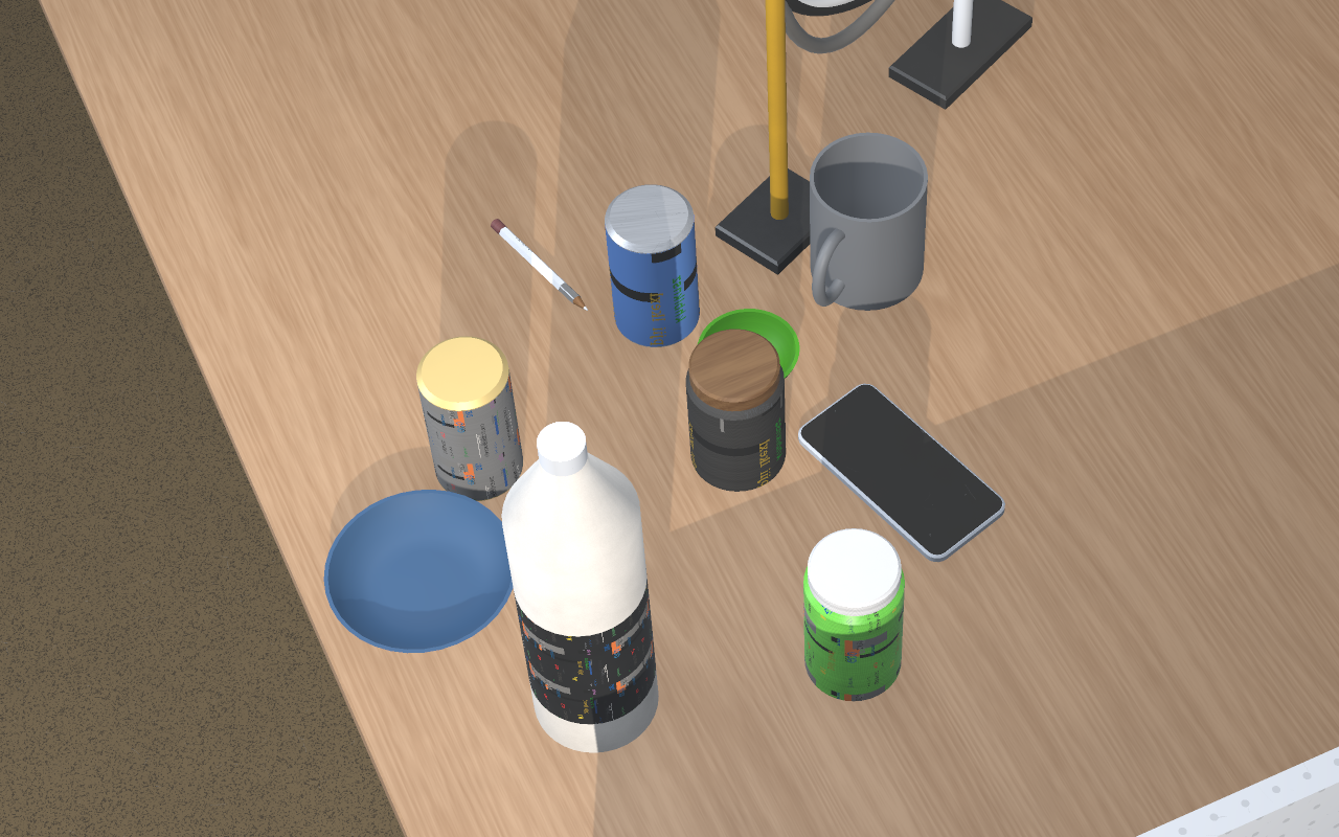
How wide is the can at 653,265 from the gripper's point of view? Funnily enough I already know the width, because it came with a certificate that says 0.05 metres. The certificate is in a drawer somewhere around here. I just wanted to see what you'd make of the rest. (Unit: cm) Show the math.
Real span = 5.0 cm (from the question)
So the width is 5.0 cm.
